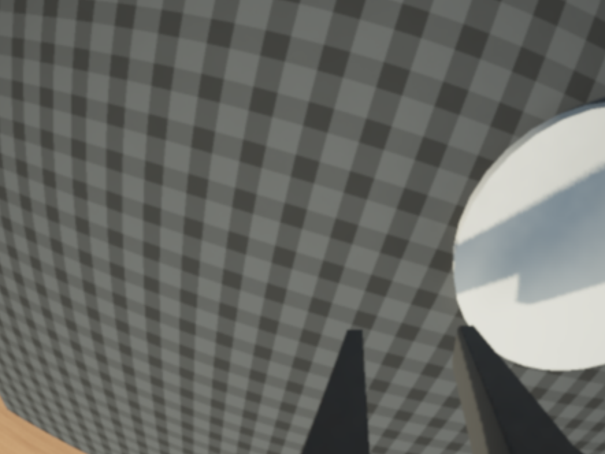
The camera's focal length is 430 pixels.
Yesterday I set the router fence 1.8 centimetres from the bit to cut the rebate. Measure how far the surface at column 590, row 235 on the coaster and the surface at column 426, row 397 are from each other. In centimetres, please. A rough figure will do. Close to 8 centimetres.
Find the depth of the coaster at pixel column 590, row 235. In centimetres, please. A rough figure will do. It's roughly 9 centimetres from the lens.
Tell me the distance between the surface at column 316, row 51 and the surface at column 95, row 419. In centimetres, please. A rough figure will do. approx 22 centimetres
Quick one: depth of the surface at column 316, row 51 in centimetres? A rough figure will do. 9 centimetres, roughly.
